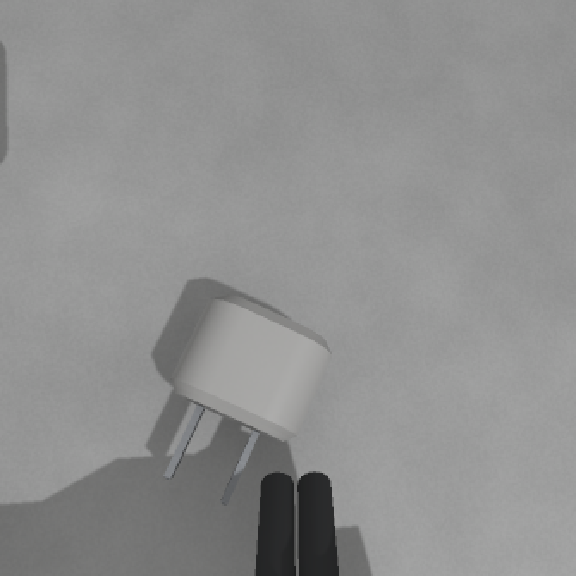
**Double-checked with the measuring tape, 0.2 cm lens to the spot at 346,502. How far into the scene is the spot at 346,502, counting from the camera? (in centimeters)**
About 14.2 cm, going by the photo. Is 0.2 cm a typo?

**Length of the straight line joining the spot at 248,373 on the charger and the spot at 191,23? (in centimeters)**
9.3 cm

